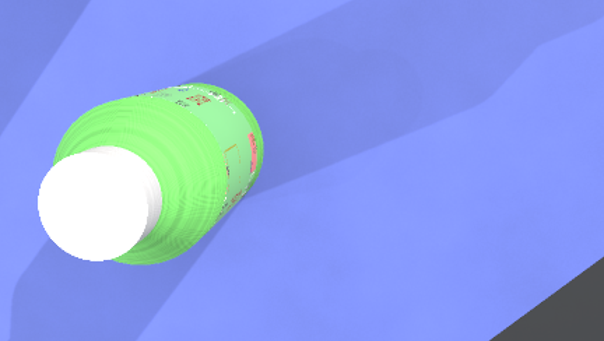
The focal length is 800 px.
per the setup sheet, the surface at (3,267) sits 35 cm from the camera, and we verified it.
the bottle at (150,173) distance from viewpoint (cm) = 23
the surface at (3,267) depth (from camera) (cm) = 35
